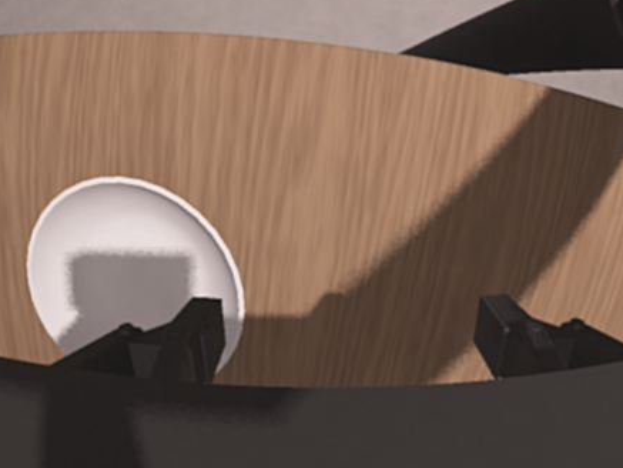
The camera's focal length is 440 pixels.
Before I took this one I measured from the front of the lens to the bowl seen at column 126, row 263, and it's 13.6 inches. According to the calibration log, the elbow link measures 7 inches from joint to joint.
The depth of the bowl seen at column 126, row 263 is 13.6 inches.
